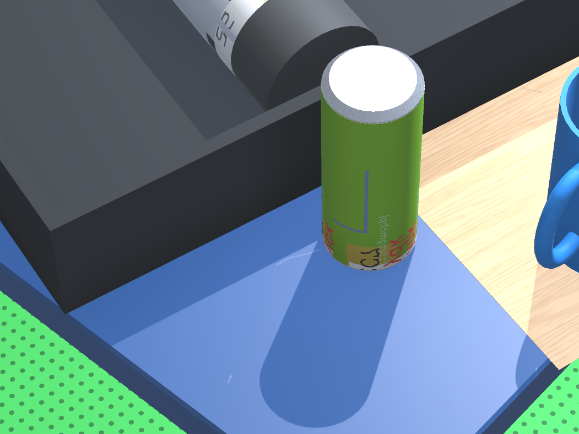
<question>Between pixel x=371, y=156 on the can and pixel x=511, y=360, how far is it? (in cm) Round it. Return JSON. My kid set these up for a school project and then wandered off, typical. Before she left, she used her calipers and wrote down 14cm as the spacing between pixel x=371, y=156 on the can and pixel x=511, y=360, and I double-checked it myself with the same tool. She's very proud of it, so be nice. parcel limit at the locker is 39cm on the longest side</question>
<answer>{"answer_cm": 14}</answer>
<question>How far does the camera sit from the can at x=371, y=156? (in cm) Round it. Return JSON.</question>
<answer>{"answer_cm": 107}</answer>
